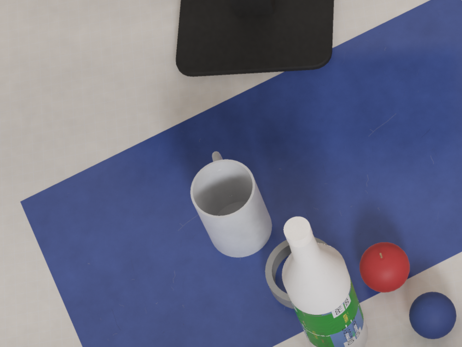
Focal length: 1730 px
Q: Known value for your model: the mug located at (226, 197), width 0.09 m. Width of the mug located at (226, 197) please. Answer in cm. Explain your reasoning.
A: Actual span ≈ 9.0 cm (from the question)
Answer: 9.0 cm
